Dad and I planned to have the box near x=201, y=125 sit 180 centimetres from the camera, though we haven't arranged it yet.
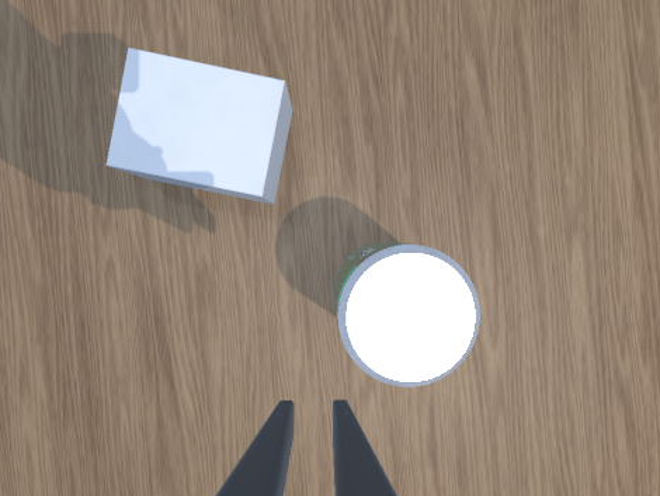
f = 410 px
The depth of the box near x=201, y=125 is 25 centimetres.
